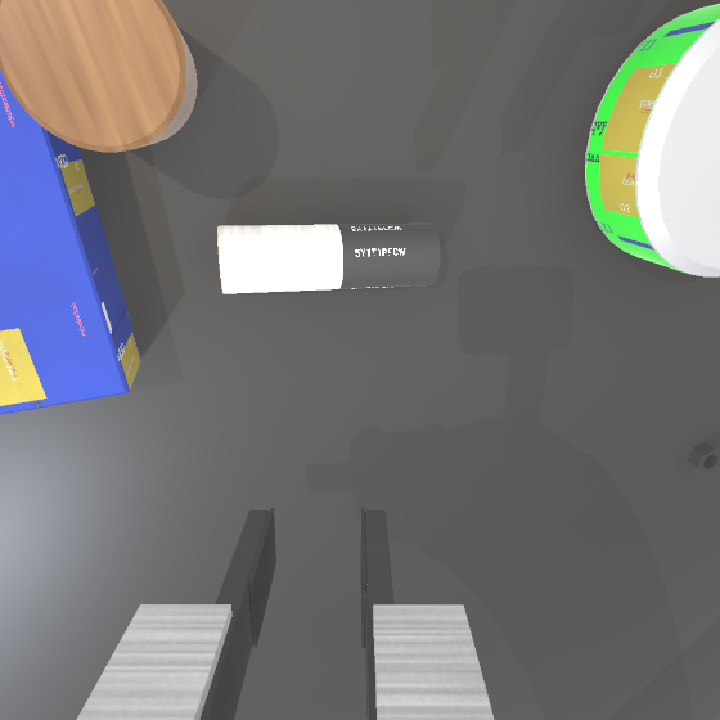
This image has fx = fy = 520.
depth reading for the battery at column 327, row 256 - 160 mm
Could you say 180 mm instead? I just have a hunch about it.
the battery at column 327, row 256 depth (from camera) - 160 mm
